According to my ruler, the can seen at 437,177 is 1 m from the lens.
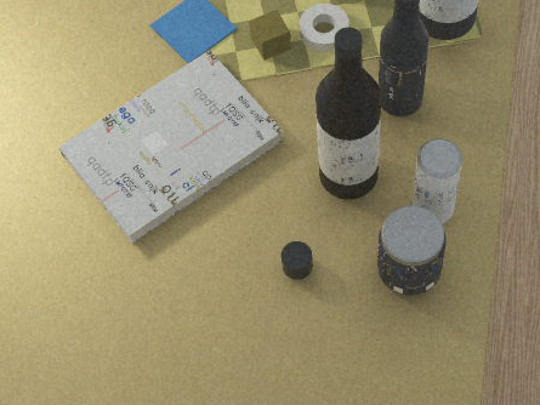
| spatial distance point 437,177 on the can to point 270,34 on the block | 0.25 m. |
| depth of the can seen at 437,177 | 1 m. |
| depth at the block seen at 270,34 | 1.15 m. |
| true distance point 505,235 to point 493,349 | 0.17 m. |
